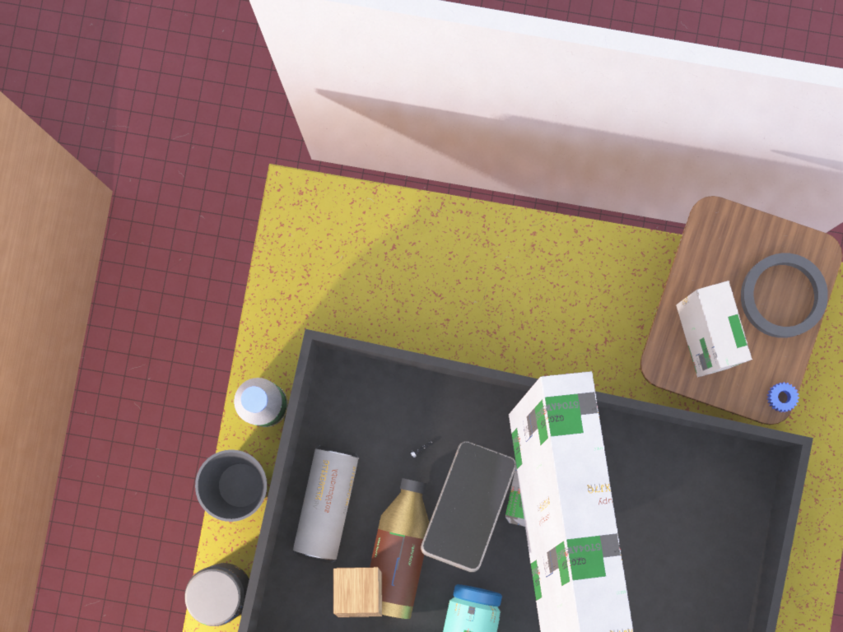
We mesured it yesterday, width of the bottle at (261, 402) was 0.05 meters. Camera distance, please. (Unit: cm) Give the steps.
Real span ≈ 5.0 cm (from the question)
Edge pixels: (251, 423), (271, 381)
Apparent span = √((271 - 251)² + (423 - 381)²) = 47 px
Focal length ≈ 1810 px
Depth = focal length · real span / apparent span = 1810 · 5.0 / 47 = 192.6 cm
